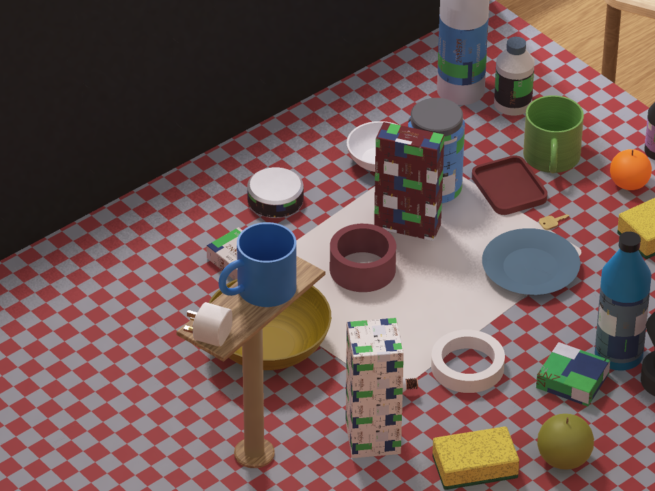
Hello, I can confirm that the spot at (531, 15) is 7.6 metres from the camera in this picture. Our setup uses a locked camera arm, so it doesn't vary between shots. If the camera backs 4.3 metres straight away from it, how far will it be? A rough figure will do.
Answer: 11.9 metres.
